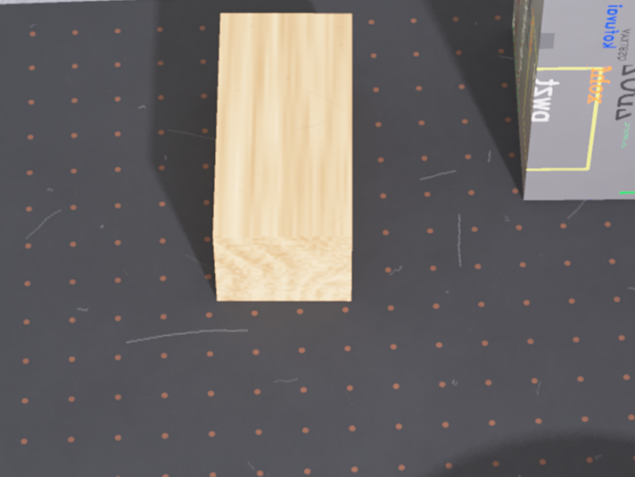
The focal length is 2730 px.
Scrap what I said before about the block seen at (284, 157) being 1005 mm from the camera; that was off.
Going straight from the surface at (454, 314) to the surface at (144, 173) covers 114 mm.
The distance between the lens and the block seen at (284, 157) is 856 mm.
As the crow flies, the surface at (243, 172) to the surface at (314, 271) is 38 mm.
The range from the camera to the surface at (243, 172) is 853 mm.
